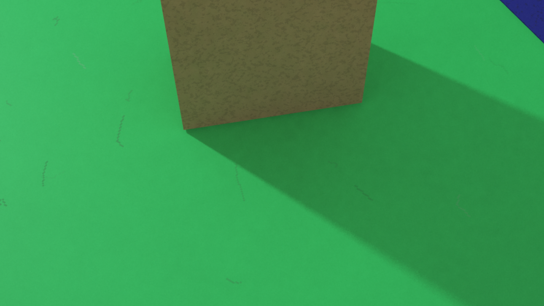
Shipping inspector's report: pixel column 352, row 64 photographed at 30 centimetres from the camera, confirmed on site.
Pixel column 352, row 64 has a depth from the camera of 30 centimetres.
